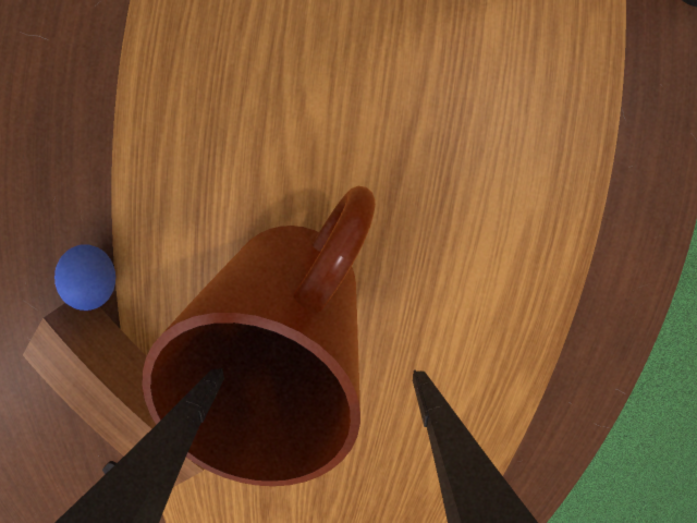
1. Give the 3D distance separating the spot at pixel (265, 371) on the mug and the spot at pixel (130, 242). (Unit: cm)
approximately 11 cm
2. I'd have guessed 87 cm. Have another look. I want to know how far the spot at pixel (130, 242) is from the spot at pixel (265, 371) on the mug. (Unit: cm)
approximately 11 cm
